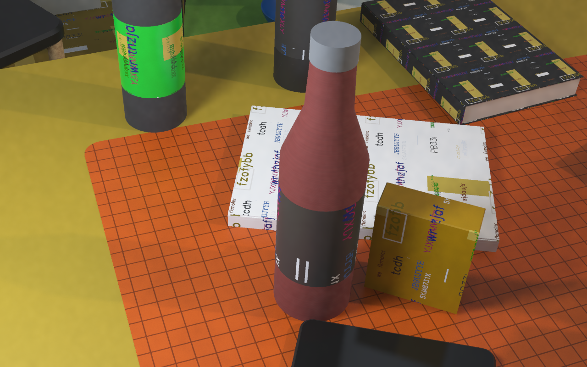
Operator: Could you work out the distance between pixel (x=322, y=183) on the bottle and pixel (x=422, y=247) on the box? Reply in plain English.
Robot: Around 11.4 centimetres, point to point.
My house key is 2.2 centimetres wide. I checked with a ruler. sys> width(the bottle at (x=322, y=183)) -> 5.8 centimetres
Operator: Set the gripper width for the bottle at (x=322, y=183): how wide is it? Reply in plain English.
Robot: 5.8 centimetres
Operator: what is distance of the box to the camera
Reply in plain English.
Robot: That's 59.1 centimetres.
